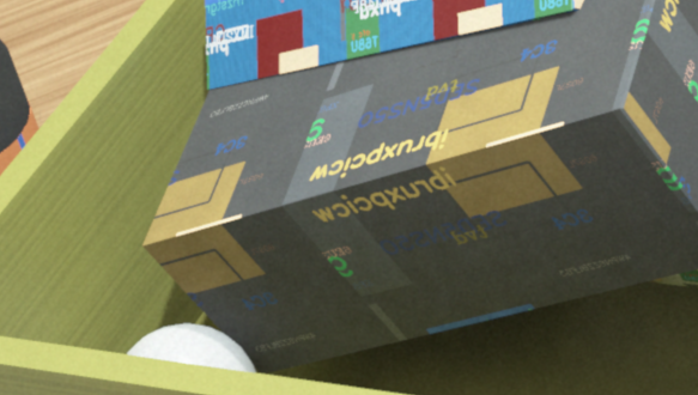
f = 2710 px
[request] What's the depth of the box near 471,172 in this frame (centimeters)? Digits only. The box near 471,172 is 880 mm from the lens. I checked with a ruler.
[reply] 88
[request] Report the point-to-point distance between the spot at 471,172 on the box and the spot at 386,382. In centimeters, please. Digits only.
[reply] 14.2
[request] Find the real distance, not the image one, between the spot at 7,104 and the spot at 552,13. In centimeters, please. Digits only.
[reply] 20.6
